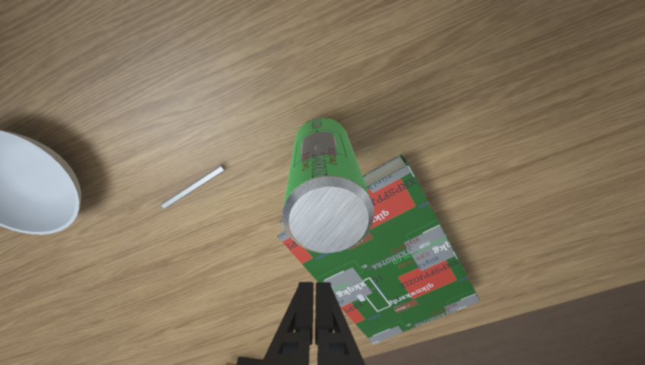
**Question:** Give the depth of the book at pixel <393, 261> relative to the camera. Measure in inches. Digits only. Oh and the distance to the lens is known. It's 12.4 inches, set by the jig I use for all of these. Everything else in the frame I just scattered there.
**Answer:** 12.4

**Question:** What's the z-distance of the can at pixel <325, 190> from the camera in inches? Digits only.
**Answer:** 5.8

